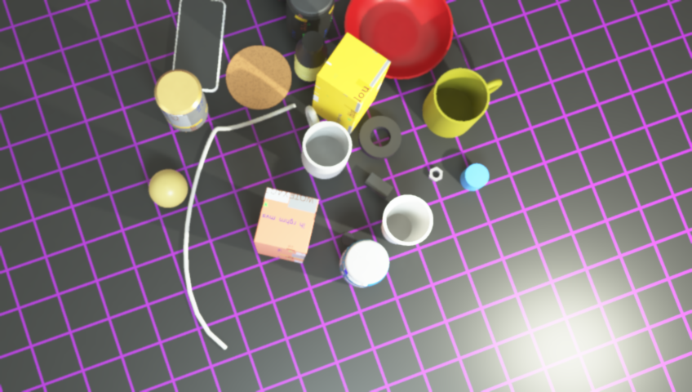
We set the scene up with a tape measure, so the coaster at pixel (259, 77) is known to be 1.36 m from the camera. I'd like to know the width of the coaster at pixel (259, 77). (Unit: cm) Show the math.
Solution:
Depth ≈ 136.0 cm (from the question)
Opposite edges: (226, 77), (290, 77)
Size in pixels = 290 - 226 = 64 px
Focal length ≈ 870 px
Actual size = depth × size in pixels / focal length = 136.0 × 64 / 870 = 10.0 cm
